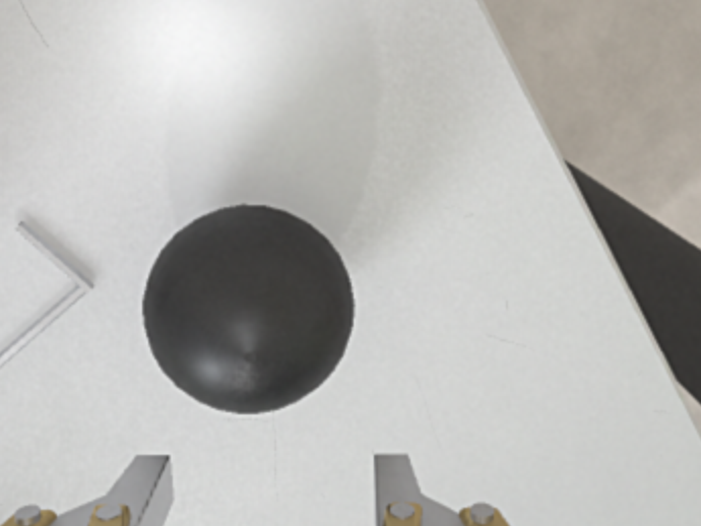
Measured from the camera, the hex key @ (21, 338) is 23.9 centimetres away.
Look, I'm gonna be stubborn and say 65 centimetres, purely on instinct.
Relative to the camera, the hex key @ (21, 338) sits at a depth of 23.9 centimetres.
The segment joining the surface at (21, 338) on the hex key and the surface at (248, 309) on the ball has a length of 9.1 centimetres.
